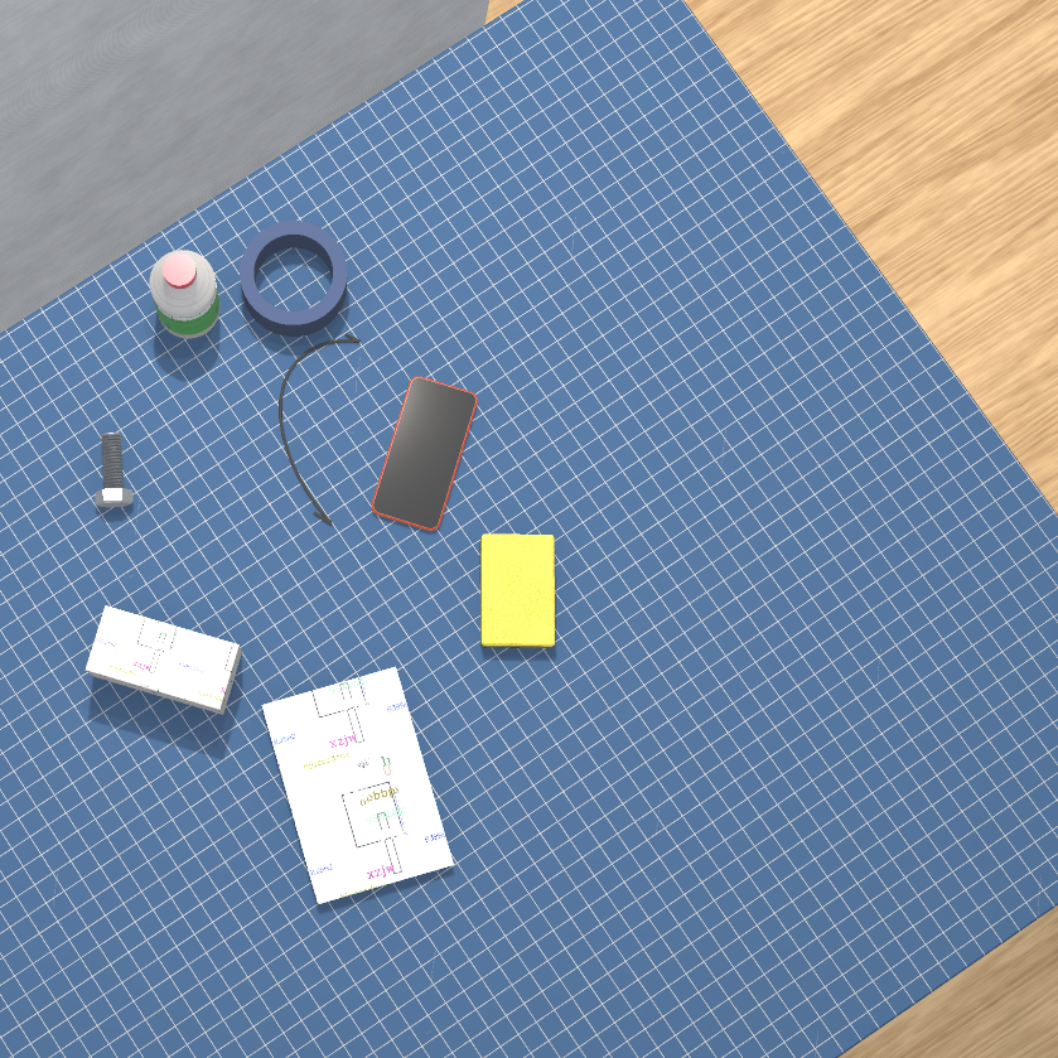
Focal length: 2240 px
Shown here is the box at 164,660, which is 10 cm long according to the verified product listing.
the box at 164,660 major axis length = 10 cm
